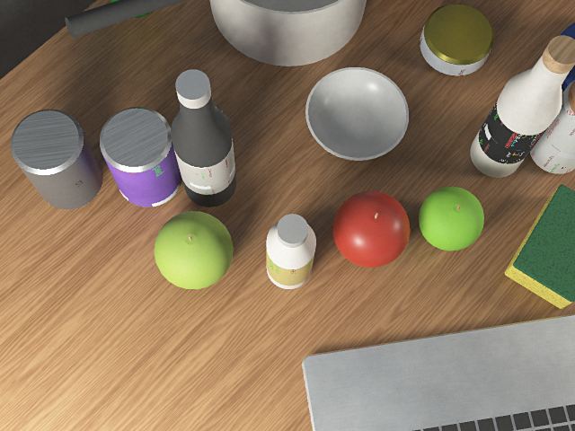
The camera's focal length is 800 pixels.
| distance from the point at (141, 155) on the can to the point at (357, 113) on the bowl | 276 mm |
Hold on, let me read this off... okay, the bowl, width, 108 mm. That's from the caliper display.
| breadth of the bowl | 108 mm |
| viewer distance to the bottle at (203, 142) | 694 mm |
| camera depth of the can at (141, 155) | 736 mm |
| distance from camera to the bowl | 864 mm |
